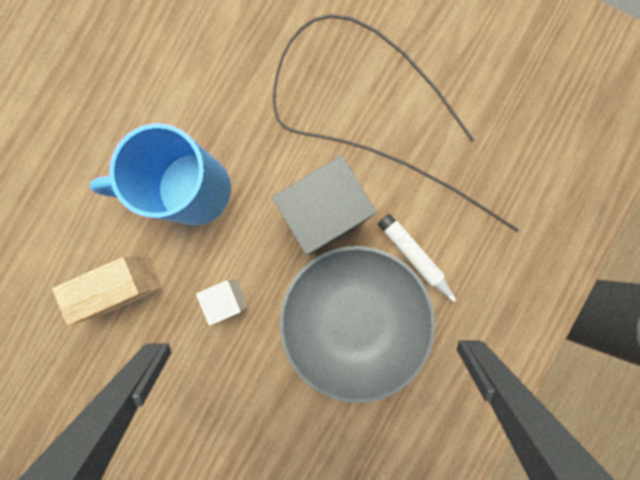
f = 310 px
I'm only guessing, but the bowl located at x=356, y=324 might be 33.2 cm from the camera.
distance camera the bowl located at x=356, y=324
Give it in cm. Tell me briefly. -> 32.5 cm from the camera.
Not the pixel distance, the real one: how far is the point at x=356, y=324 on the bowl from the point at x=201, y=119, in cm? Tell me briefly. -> Roughly 27.7 cm.
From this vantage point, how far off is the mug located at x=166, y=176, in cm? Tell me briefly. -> That's 33.5 cm.
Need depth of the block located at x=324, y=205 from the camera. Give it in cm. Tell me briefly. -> The depth is 24.8 cm.
